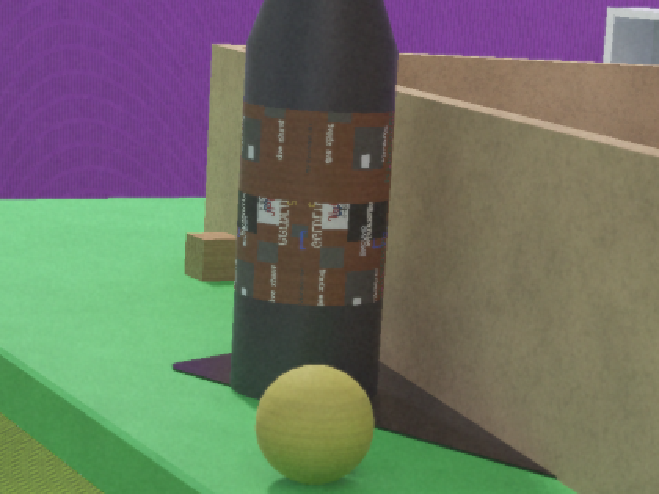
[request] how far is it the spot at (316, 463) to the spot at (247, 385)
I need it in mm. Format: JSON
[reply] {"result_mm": 129}
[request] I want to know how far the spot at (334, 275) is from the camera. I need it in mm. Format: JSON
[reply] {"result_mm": 691}
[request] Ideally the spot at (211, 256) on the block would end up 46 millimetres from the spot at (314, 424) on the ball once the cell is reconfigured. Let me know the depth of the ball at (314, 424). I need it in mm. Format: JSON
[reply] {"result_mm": 578}
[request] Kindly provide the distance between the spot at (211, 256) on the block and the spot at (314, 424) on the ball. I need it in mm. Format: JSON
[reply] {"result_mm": 383}
